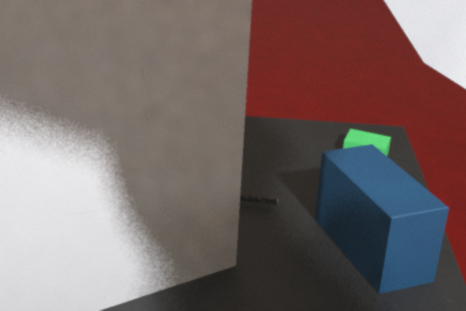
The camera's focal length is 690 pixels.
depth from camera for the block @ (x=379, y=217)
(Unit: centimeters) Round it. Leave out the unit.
47

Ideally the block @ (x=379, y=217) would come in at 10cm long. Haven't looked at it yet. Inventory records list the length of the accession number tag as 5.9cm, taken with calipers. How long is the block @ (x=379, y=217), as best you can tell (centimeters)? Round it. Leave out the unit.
11

